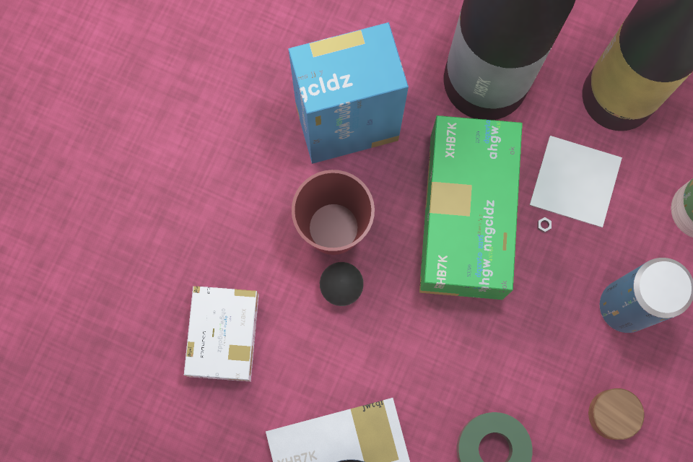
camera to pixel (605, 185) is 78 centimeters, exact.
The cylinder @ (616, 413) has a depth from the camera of 73 centimeters.
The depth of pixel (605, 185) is 78 centimeters.
